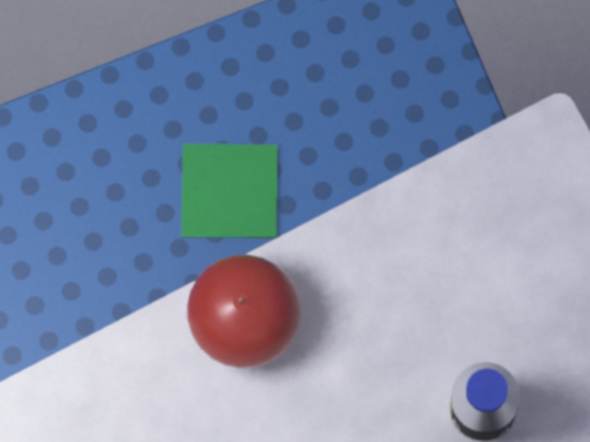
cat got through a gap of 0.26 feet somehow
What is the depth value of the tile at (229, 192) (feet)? Approximately 7.9 feet
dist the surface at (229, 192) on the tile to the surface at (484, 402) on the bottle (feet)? Approximately 0.9 feet
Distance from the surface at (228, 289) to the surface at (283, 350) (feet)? Approximately 0.2 feet
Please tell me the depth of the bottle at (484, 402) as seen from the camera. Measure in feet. Approximately 7.4 feet
